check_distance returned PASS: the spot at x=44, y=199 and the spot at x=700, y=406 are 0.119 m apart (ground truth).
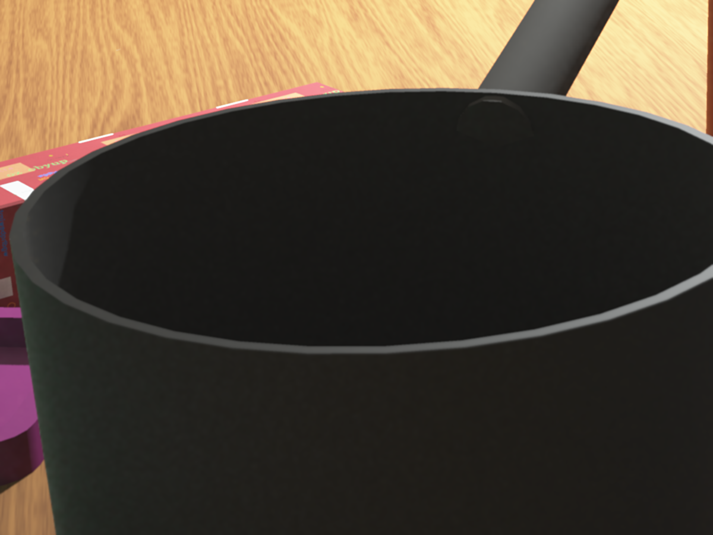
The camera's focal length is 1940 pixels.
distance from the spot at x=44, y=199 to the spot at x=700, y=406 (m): 0.119
